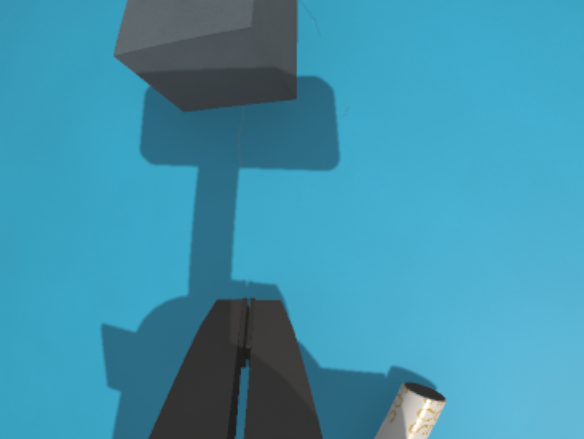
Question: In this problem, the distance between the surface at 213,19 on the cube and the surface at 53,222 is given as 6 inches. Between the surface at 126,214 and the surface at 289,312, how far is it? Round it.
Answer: 4 inches

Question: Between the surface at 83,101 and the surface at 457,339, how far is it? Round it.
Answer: 9 inches

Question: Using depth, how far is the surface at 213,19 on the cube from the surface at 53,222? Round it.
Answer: 6 inches

